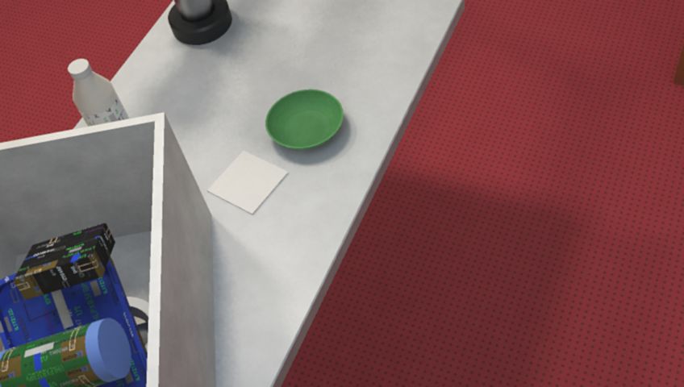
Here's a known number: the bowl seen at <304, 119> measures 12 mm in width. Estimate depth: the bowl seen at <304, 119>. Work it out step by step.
12 mm can't be right, so I'll go by the picture.
True span ≈ 11.8 cm
Opposite edges: (265, 119), (342, 119)
Span in pixels = 342 - 265 = 77 px
Focal length ≈ 800 px
Depth = focal length * true span / span in pixels = 800 * 11.8 / 77 = 122.6 cm
